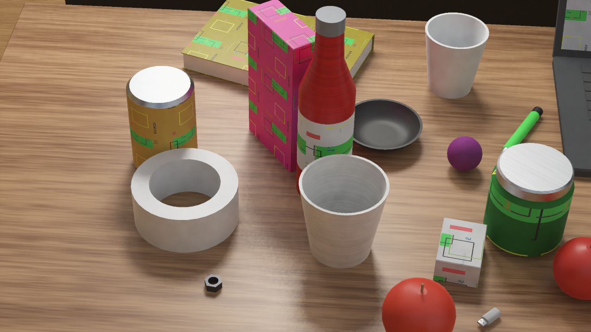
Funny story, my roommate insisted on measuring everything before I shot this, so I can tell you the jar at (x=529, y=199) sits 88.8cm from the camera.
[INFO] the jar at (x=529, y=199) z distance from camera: 88.8cm
